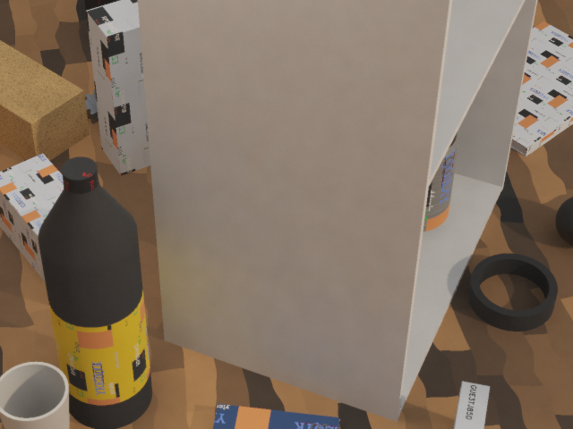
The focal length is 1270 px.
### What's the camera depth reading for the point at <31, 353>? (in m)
1.335 m

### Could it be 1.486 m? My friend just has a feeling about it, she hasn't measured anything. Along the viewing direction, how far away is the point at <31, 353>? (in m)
1.335 m

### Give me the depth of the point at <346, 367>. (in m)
1.255 m

